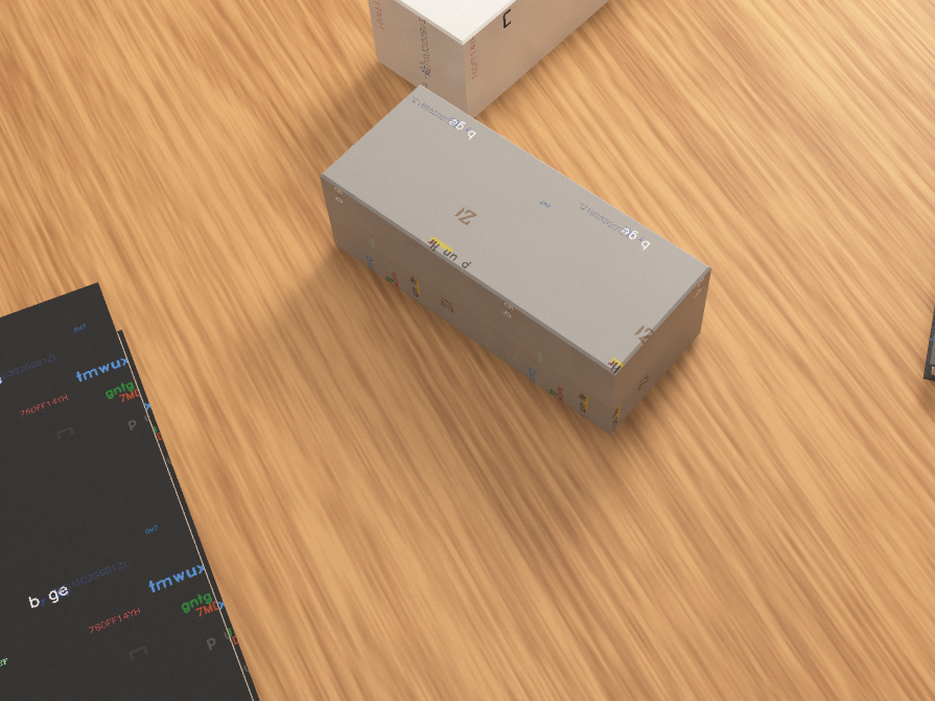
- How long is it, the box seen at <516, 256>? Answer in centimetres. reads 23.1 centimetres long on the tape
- 23.1 centimetres
